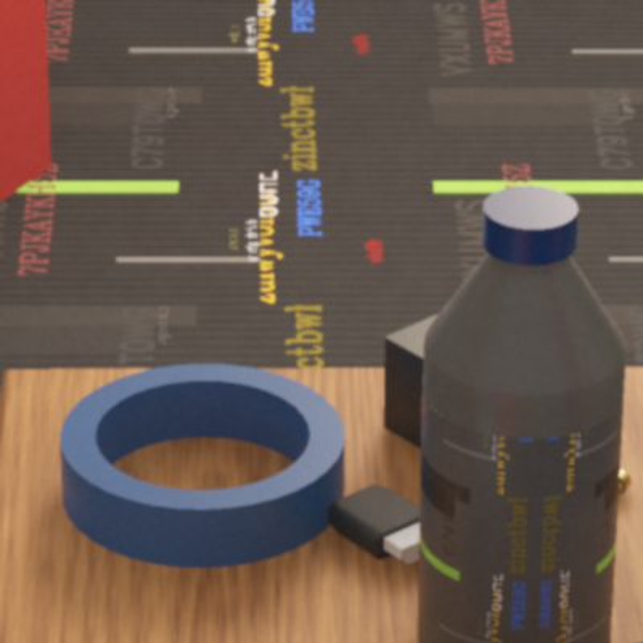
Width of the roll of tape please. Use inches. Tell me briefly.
roughly 3.9 inches

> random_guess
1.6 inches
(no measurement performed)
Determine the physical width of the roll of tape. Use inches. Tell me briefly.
Maybe 3.9 inches.

